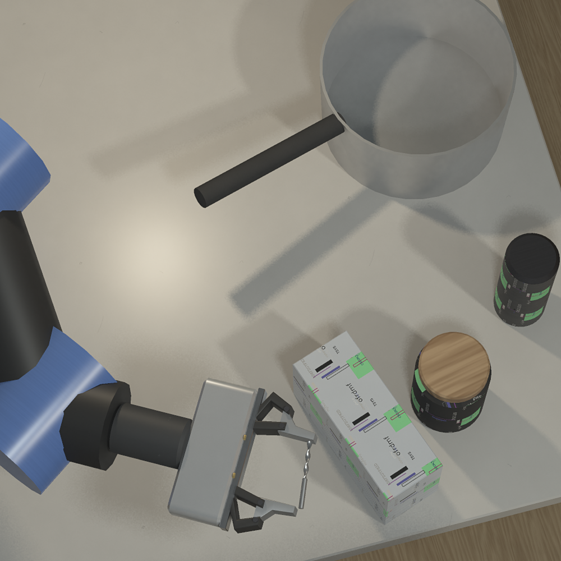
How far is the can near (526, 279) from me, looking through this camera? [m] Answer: Around 1.8 metres.
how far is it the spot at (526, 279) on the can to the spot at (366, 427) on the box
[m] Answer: Around 0.2 metres.
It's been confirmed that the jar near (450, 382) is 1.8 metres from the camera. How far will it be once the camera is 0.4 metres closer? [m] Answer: 1.4 metres.
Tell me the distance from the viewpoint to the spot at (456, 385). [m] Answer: Around 1.8 metres.
